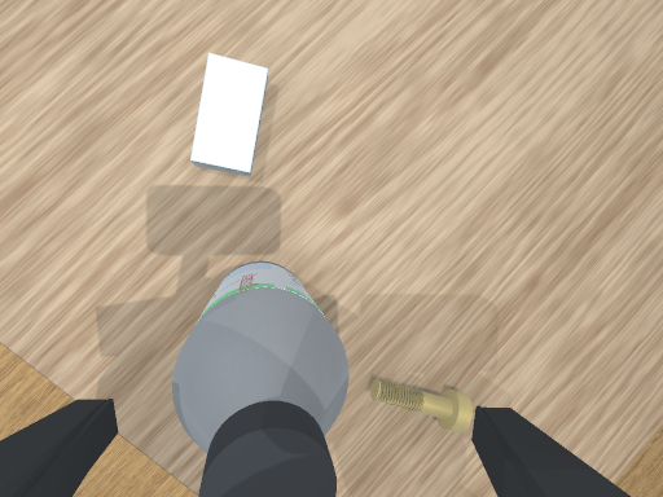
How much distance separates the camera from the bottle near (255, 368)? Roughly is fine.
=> 4 inches
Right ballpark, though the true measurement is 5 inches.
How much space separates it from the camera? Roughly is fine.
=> 5 inches
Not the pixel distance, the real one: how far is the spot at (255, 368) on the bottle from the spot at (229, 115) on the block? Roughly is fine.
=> 8 inches
